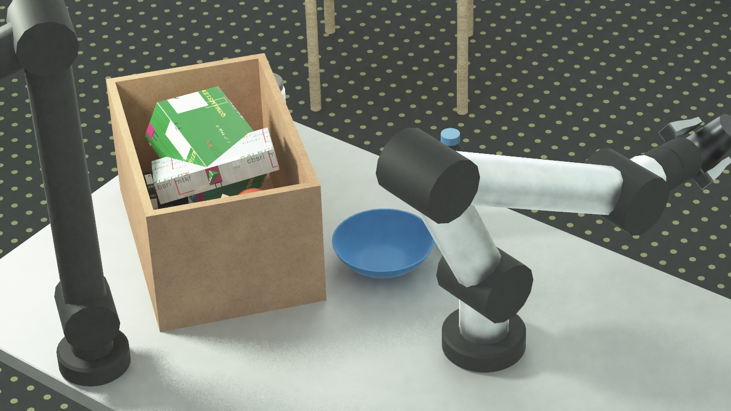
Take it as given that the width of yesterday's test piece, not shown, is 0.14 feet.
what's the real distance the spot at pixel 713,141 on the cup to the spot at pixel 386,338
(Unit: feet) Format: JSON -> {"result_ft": 2}
